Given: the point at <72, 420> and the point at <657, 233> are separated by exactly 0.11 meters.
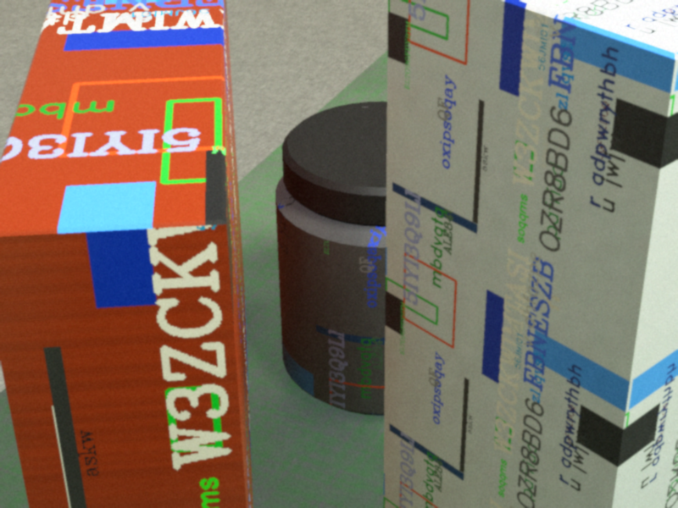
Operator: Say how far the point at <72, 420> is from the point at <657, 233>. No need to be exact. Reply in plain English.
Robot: The stated value is 0.11 meters.
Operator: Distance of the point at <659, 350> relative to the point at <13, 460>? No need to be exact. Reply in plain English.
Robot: Straight line: 0.21 meters.
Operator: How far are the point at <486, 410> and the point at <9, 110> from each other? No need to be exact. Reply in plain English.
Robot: It comes to 1.52 meters.
